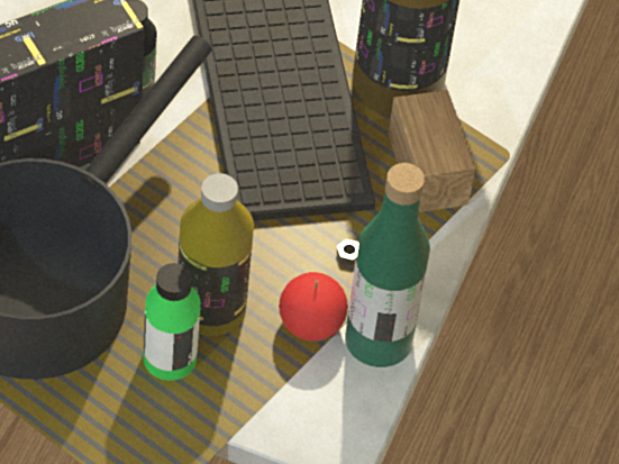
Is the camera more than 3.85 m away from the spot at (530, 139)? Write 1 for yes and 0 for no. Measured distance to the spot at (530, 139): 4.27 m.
1

